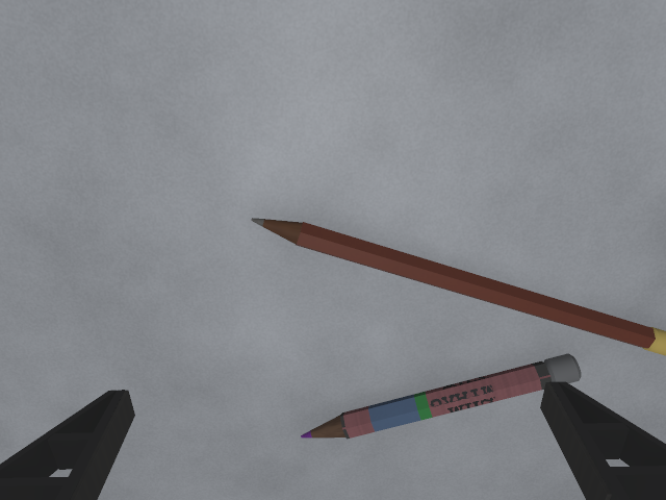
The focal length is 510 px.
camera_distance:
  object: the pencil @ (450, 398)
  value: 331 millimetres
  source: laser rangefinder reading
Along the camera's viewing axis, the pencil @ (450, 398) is 331 millimetres out.
